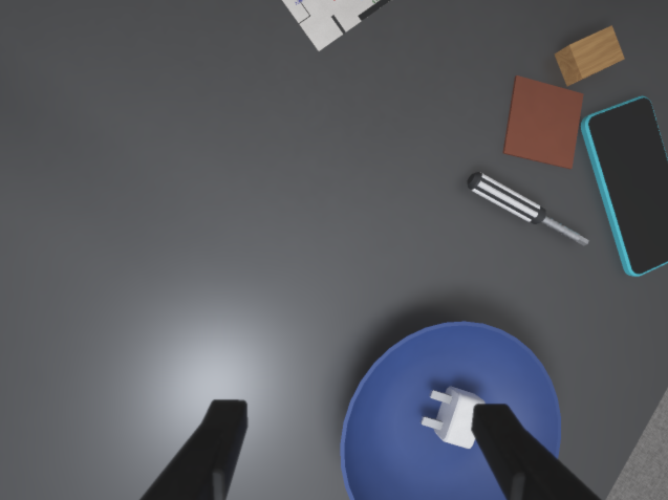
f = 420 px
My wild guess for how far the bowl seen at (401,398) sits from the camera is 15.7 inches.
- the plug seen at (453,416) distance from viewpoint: 12.8 inches
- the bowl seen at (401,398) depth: 13.5 inches
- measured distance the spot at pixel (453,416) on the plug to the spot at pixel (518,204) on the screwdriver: 7.1 inches
